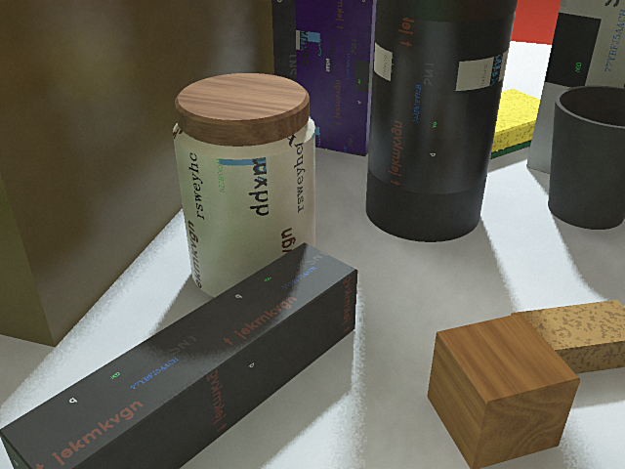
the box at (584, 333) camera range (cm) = 33.8
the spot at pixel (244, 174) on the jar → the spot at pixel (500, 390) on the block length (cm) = 16.7
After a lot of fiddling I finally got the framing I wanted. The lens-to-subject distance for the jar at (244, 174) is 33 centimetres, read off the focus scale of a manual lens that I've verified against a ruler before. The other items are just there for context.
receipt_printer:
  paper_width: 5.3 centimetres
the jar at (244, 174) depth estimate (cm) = 33
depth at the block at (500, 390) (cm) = 26.8
